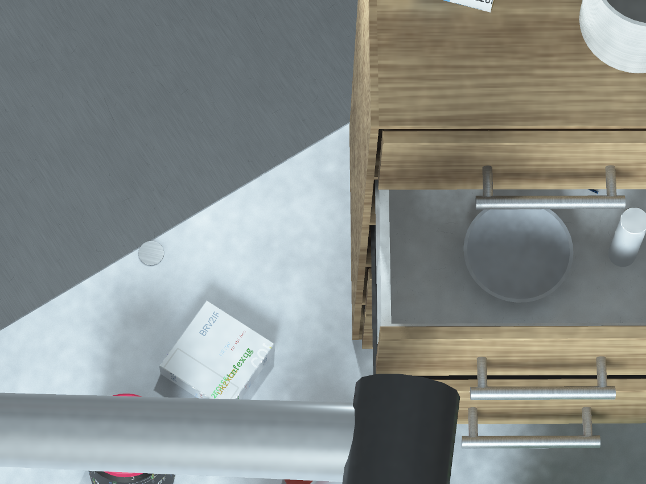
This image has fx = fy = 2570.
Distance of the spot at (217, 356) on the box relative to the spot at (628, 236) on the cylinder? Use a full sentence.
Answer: A string stretched from the spot at (628, 236) on the cylinder to the spot at (217, 356) on the box would measure 52 cm.
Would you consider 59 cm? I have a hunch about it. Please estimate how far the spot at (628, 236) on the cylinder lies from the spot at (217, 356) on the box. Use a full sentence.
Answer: Measured point to point, the spot at (628, 236) on the cylinder and the spot at (217, 356) on the box are 52 cm apart.
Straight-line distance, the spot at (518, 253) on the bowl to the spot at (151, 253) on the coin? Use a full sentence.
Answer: A string stretched from the spot at (518, 253) on the bowl to the spot at (151, 253) on the coin would measure 49 cm.
